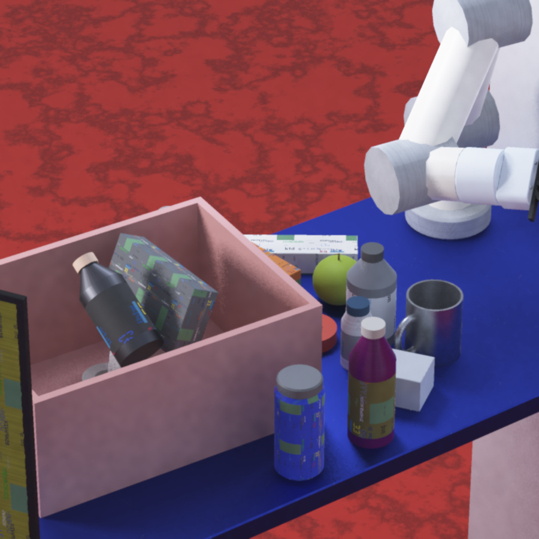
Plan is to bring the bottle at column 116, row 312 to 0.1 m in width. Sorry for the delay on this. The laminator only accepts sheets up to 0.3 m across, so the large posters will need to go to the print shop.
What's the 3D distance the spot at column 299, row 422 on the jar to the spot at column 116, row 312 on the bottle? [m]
~0.27 m.
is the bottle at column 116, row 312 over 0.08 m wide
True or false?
False.
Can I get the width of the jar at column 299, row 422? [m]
~0.06 m.
